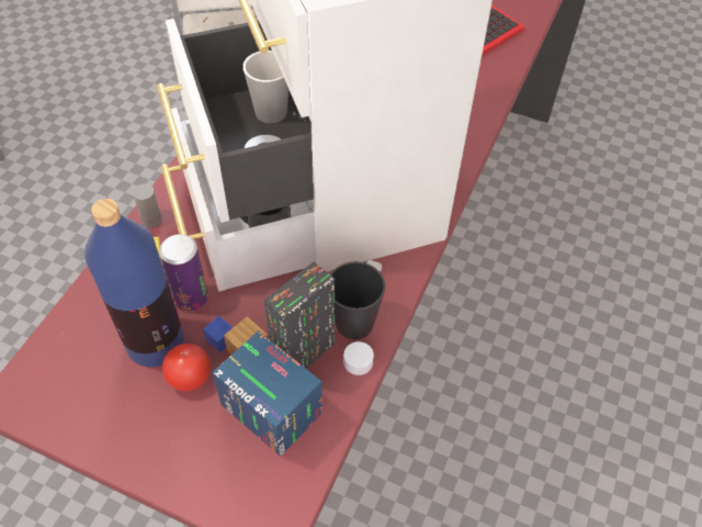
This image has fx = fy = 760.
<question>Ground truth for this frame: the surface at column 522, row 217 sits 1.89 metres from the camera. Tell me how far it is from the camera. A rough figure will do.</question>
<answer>1.89 metres</answer>
